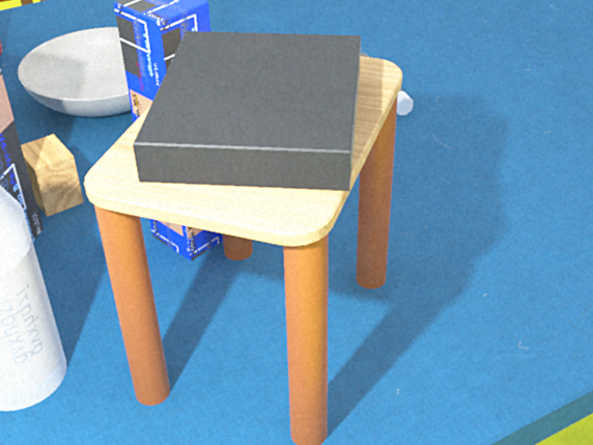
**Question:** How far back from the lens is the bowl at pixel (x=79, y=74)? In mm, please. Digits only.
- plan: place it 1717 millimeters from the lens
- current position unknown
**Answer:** 801

